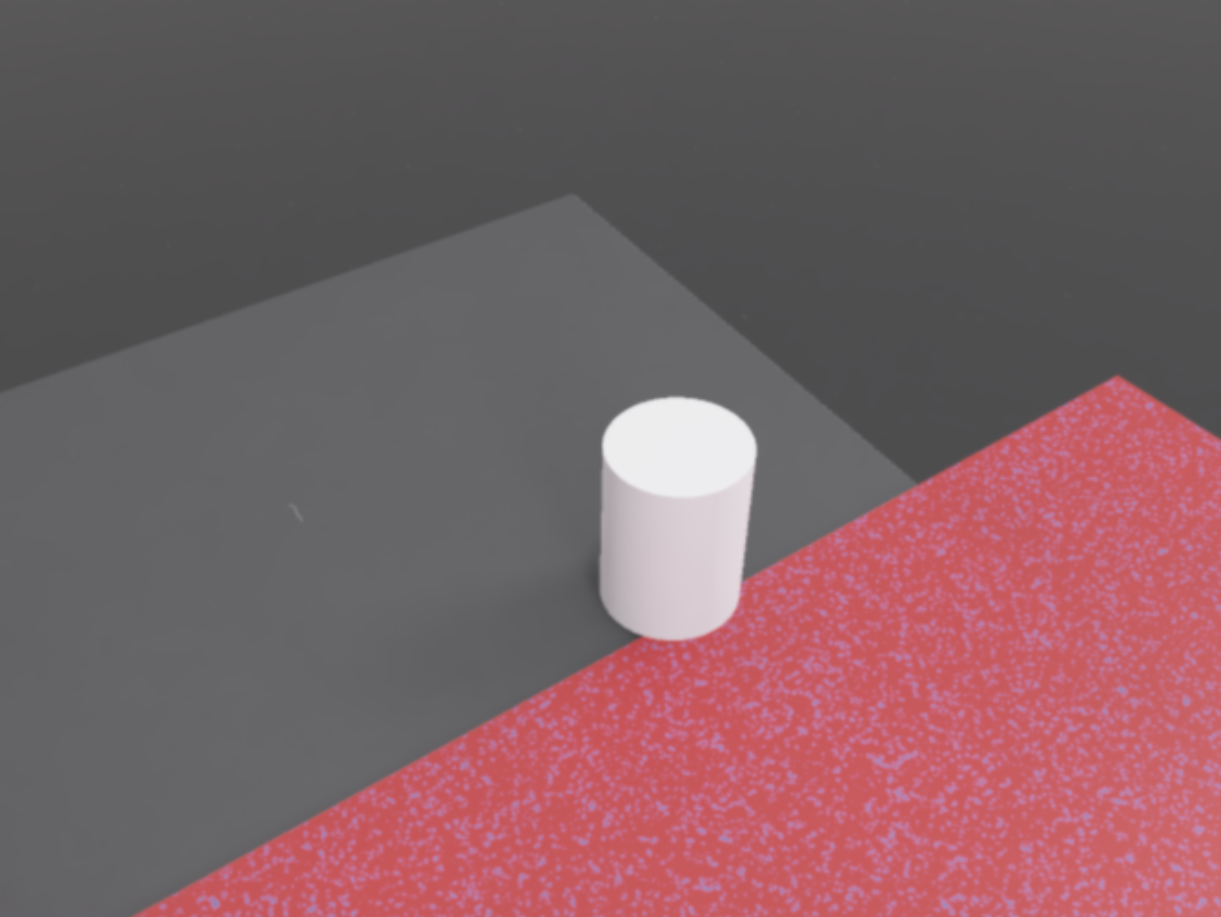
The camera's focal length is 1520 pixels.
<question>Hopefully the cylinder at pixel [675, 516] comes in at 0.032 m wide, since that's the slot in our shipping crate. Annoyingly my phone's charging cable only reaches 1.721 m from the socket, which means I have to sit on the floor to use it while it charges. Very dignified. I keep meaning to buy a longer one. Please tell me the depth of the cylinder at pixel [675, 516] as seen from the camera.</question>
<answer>0.368 m</answer>
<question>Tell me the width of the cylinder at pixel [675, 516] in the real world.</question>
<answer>0.036 m</answer>
